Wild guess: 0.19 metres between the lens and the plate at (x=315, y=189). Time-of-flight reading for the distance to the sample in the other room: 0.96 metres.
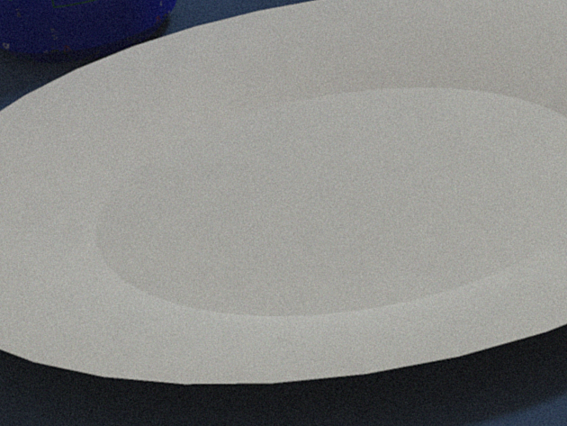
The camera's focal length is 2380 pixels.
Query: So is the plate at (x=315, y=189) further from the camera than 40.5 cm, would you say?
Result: Yes.
